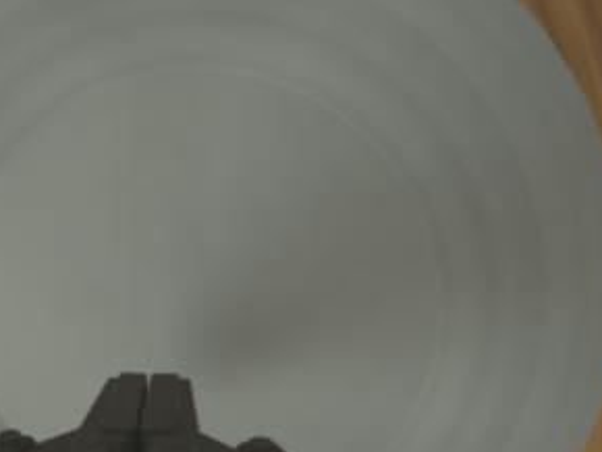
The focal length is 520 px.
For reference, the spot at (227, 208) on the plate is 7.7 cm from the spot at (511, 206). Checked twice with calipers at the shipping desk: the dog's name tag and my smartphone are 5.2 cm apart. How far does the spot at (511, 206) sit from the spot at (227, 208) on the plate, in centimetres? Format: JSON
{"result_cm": 7.7}
